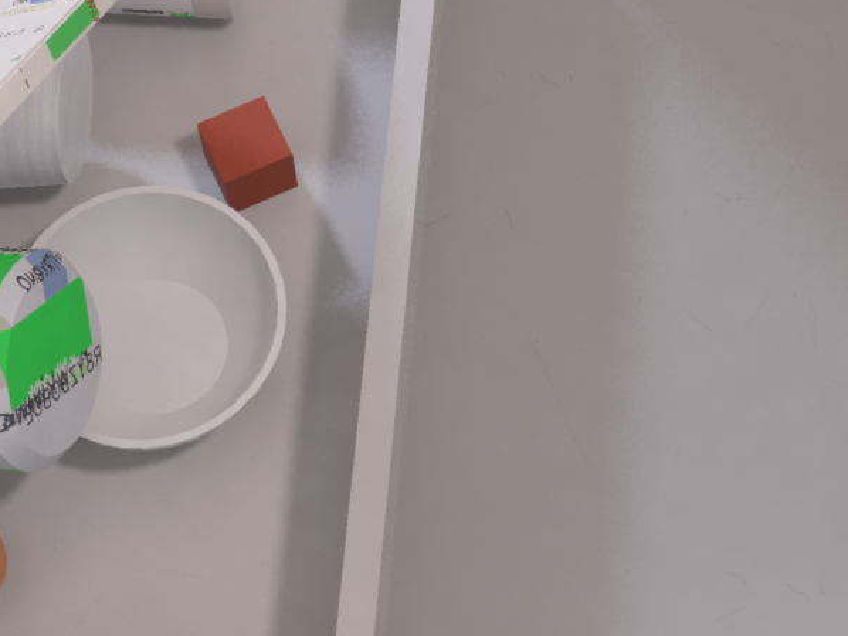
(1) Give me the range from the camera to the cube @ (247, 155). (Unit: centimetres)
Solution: ~77.1 cm
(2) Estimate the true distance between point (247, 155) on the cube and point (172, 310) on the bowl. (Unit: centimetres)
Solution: ~6.6 cm
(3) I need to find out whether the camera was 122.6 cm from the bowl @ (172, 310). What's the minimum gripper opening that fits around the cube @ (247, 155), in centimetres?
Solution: ~3 cm
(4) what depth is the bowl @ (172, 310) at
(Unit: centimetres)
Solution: ~77.5 cm
